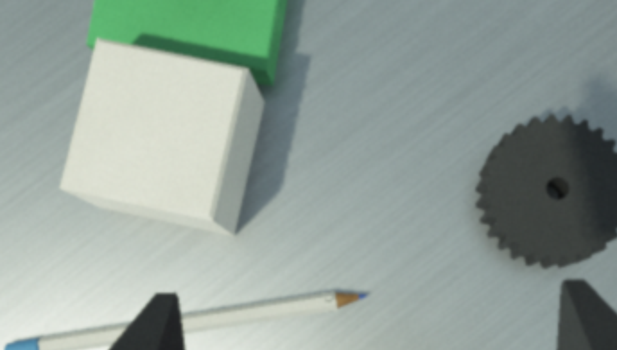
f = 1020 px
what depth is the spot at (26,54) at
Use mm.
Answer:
399
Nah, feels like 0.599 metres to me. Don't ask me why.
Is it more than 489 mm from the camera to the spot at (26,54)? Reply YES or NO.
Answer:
NO
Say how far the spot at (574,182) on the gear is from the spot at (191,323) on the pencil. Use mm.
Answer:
146
